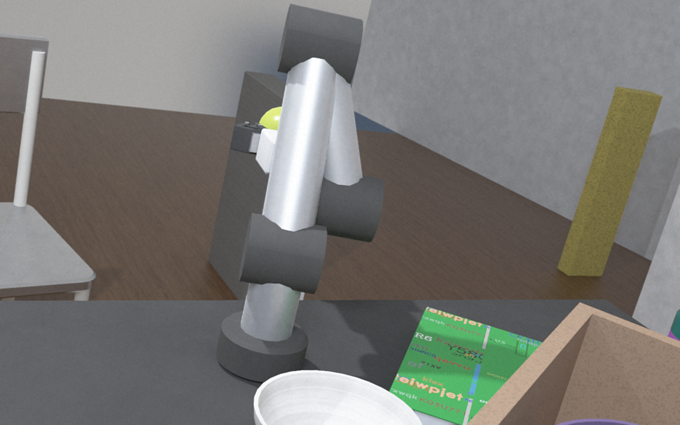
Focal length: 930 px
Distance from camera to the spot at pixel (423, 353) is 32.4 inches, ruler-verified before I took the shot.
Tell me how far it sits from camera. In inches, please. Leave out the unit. 32.4
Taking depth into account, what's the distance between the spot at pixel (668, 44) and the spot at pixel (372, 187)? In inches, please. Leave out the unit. 147.9
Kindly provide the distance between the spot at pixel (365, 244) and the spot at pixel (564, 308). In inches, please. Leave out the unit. 100.2
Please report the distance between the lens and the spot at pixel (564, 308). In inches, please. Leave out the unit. 42.8
